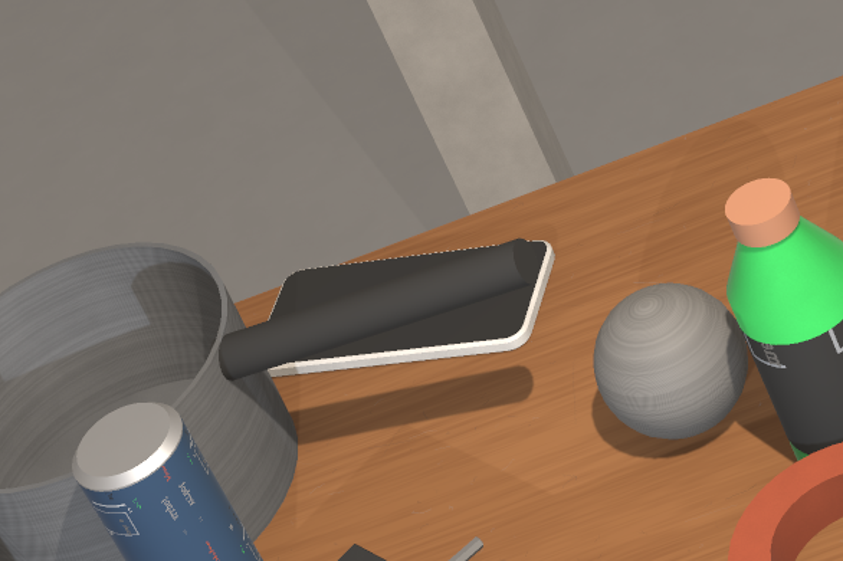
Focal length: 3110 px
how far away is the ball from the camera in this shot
about 1.41 m

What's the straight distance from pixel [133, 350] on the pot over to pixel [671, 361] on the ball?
about 0.34 m

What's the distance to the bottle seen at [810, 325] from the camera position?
about 1.35 m

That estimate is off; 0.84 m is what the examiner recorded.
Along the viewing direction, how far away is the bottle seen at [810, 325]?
0.84 m

